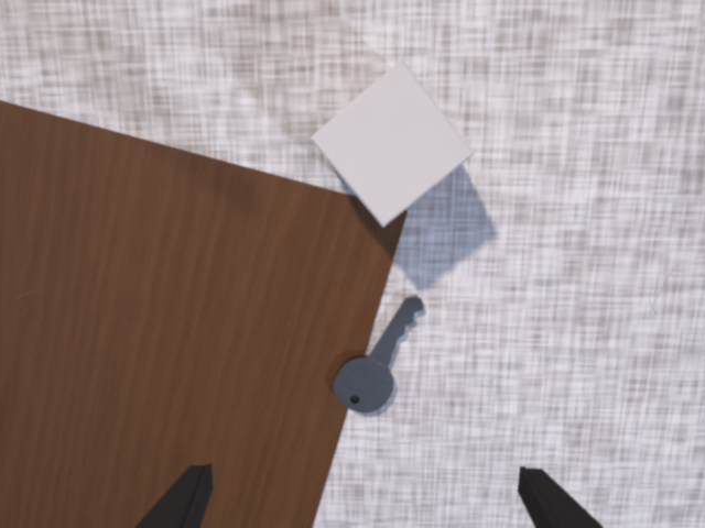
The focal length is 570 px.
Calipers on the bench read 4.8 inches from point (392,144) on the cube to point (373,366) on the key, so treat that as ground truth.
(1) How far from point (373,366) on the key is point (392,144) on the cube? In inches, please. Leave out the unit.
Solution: 4.8
